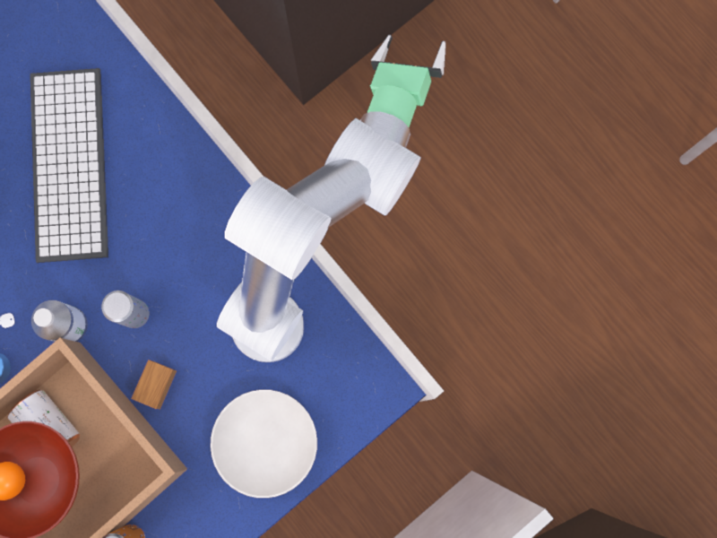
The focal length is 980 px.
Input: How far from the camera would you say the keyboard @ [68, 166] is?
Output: 1.8 m
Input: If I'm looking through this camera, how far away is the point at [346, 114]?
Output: 2.8 m
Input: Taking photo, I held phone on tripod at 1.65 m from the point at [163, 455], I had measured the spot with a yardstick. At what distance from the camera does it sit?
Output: 1.65 m
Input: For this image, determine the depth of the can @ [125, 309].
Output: 1.64 m
